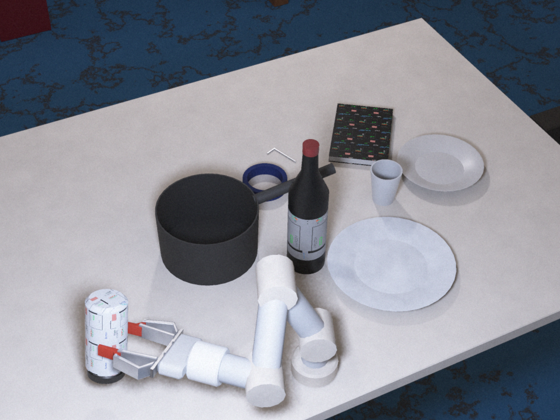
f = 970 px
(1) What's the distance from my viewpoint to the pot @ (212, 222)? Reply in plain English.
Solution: Relative to the camera, the pot @ (212, 222) sits at a depth of 6.6 ft.
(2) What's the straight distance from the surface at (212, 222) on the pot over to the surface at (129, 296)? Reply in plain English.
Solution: A string stretched from the surface at (212, 222) on the pot to the surface at (129, 296) would measure 0.8 ft.
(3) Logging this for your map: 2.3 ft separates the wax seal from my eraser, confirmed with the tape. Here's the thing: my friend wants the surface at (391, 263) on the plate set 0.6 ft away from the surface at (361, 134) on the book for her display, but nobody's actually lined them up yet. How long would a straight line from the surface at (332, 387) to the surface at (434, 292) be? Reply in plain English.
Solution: From the surface at (332, 387) to the surface at (434, 292) it is 1 ft.
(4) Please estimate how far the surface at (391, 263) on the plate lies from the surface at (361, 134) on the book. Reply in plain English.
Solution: The 3D distance between the surface at (391, 263) on the plate and the surface at (361, 134) on the book comes to 1.3 ft.
